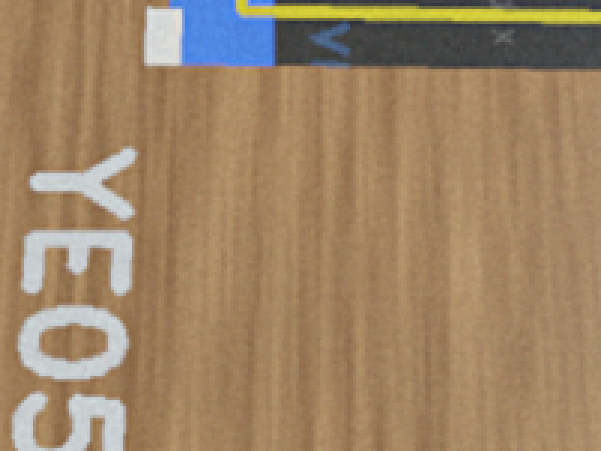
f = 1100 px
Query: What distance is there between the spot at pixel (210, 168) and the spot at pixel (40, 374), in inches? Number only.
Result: 1.8
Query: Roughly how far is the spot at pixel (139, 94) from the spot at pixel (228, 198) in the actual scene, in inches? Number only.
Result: 1
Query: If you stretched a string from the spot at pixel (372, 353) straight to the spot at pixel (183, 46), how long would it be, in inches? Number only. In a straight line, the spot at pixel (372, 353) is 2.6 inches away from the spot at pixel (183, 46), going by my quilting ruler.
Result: 2.6
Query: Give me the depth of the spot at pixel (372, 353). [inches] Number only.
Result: 7.3
